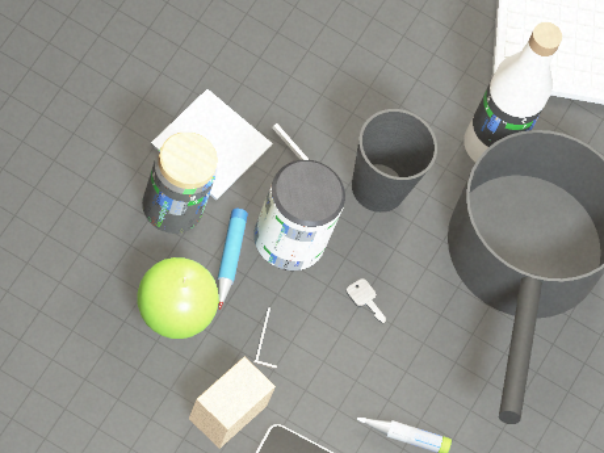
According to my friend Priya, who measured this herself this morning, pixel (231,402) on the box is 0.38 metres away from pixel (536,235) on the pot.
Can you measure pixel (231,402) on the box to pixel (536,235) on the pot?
0.38 metres
